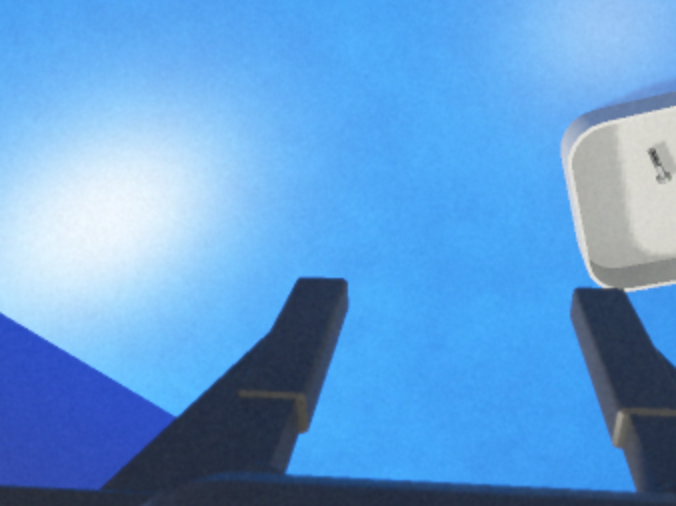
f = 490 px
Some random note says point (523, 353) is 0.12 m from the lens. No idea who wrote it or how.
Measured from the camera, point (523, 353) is 0.398 m away.
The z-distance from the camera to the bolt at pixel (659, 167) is 0.282 m.
